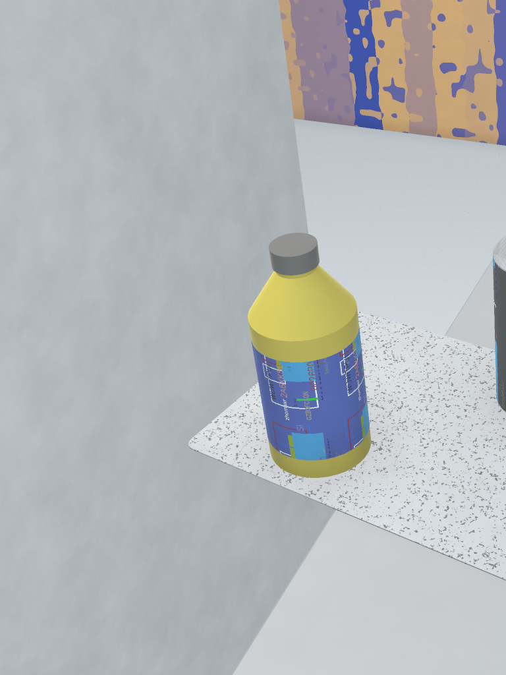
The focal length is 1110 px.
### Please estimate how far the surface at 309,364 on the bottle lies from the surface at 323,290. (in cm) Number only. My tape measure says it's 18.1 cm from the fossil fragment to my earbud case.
4.6

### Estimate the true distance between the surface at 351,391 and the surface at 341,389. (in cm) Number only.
1

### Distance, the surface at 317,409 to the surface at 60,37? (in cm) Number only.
38.3

